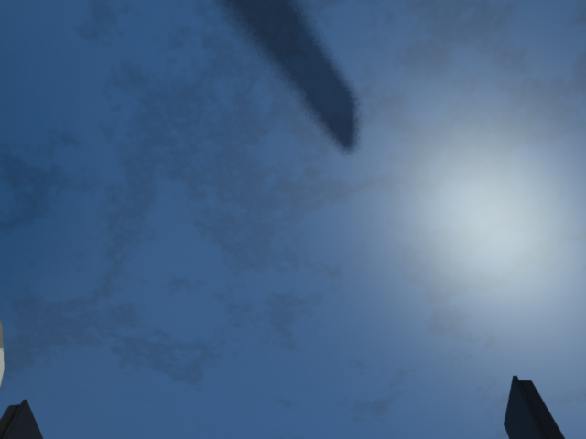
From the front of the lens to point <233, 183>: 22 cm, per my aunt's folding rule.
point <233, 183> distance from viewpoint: 22 cm.
